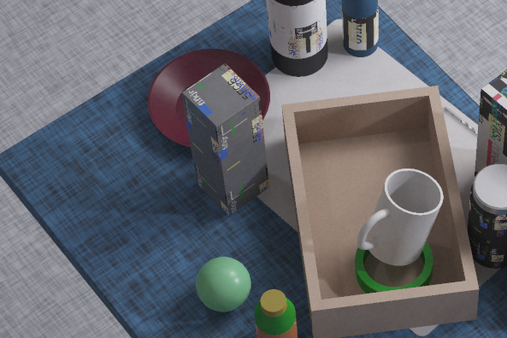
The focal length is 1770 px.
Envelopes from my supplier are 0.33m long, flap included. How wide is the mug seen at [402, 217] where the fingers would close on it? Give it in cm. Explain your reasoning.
Depth ≈ 211.0 cm
Opposite edges: (377, 203), (429, 230)
Apparent span = sqrt((429 - 377)^2 + (230 - 203)^2) = 59 px
Physical span = depth * apparent span / focal length = 211.0 * 59 / 1770 = 7.0 cm
